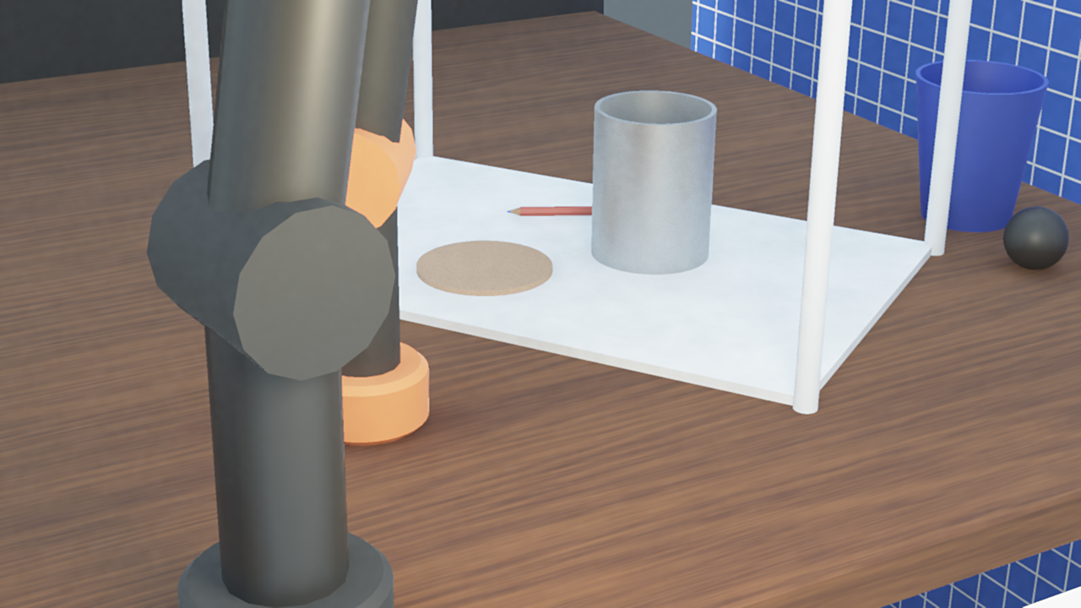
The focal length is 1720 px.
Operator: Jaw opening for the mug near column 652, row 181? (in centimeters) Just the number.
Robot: 7.8
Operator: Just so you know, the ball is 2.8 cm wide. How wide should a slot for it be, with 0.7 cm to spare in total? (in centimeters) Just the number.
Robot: 3.5
